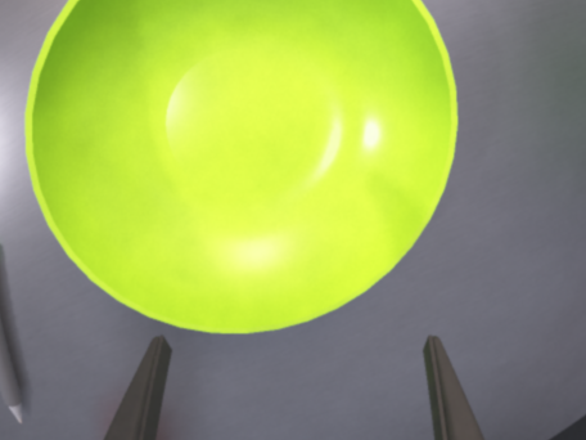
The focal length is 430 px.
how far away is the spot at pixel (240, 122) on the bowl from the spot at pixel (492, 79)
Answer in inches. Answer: about 5.5 in
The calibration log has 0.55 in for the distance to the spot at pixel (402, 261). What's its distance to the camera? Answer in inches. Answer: It looks closer to 10 in, so I'd double-check that 0.55 in.
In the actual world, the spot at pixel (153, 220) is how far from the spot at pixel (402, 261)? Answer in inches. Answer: about 5.8 in
